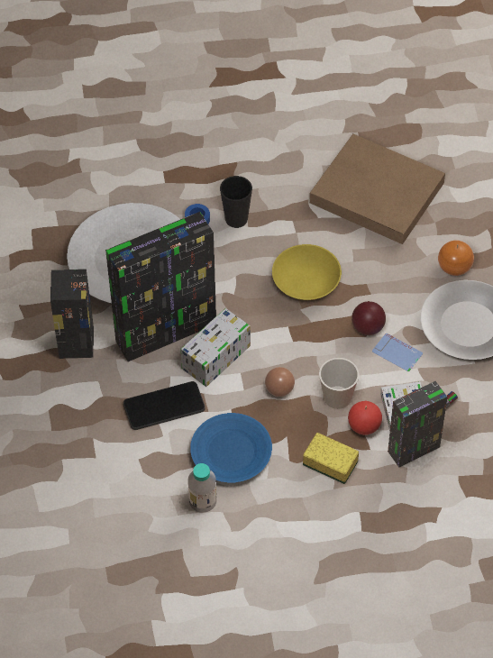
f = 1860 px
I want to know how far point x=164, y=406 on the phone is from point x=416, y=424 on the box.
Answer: approx. 0.5 m
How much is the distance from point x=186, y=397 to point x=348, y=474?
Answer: approx. 0.4 m
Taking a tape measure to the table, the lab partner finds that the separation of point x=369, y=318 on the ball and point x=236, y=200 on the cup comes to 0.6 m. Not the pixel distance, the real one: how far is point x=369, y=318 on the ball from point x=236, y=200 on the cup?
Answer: 0.6 m
